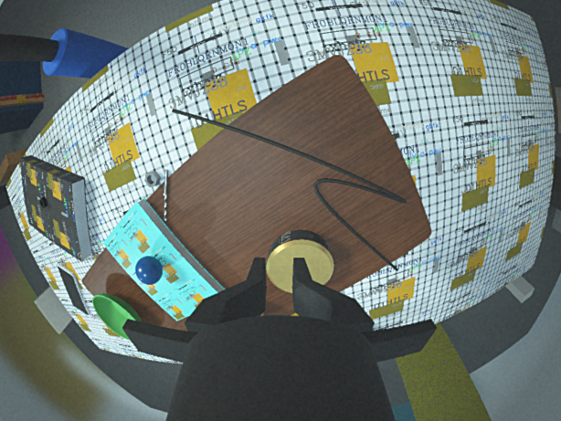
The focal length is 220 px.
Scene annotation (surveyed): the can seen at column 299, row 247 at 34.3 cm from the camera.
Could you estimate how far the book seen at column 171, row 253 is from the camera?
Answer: 38.6 cm.
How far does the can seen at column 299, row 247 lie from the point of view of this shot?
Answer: 34.3 cm.
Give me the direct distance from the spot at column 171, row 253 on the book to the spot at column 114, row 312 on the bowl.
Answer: 42 cm
